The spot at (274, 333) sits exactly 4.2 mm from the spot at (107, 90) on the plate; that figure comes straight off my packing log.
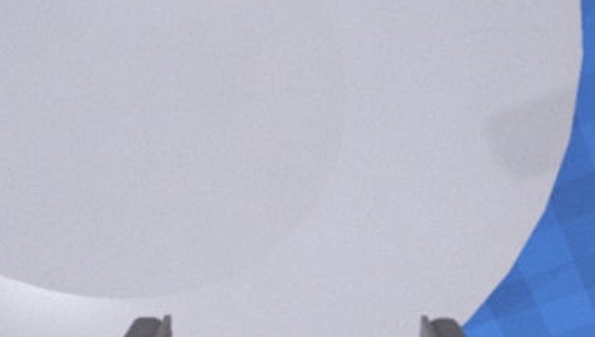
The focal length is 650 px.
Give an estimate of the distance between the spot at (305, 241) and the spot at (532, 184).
approximately 57 mm
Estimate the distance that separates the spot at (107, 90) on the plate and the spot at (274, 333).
It looks closer to 77 mm, so I'd double-check that 4.2 mm.
